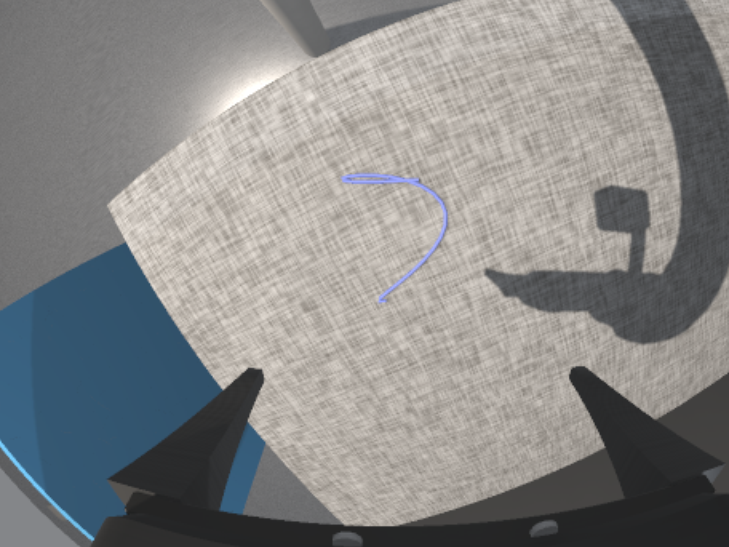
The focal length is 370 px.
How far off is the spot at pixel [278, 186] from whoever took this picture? approximately 30.2cm
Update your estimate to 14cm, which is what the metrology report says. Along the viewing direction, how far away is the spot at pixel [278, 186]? 14cm
